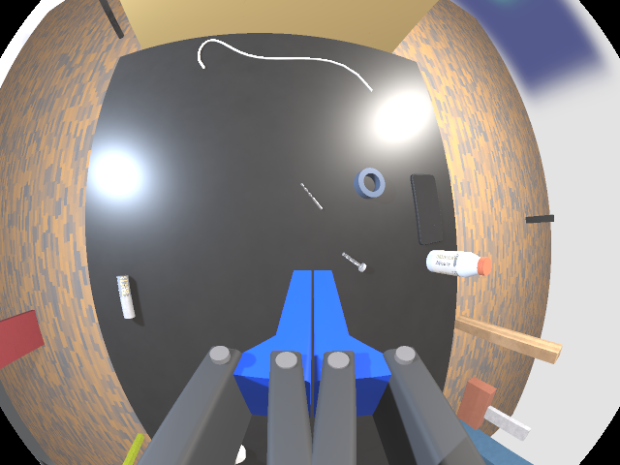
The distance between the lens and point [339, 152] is 0.362m.
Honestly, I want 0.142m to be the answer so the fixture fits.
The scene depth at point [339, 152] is 0.362m.
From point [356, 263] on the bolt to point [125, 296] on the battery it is 0.384m.
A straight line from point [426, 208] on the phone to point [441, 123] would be 1.662m long.
